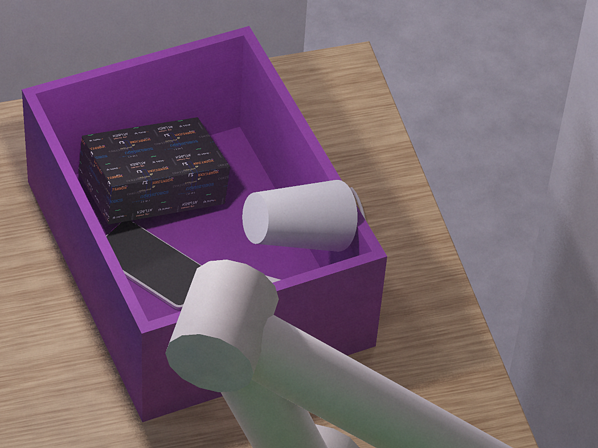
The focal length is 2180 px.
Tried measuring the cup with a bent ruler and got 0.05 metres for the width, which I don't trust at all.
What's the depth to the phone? Approximately 2.67 metres
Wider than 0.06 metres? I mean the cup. Yes
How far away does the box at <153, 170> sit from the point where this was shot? Approximately 2.67 metres
